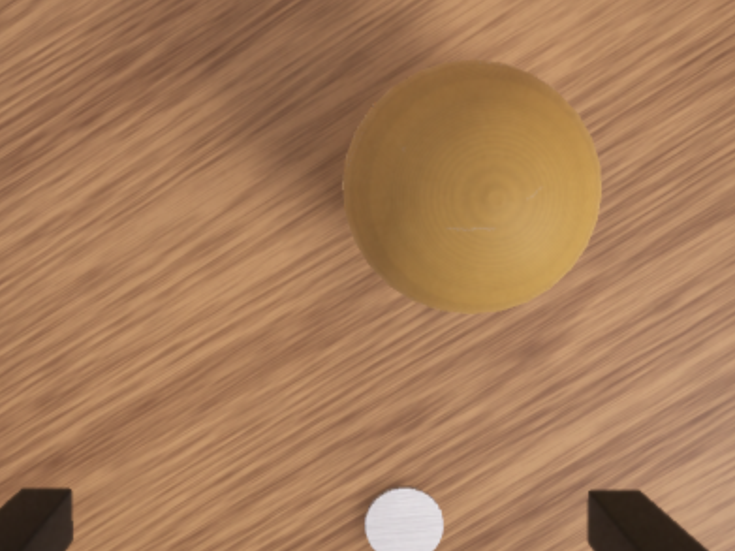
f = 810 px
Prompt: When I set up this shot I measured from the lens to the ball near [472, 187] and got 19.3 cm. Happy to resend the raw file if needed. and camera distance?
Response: 19.3 cm

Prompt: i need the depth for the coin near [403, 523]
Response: approximately 28.1 cm

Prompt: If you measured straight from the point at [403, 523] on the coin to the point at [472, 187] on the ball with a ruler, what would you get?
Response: approximately 13.7 cm

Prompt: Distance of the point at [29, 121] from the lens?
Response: approximately 25.1 cm

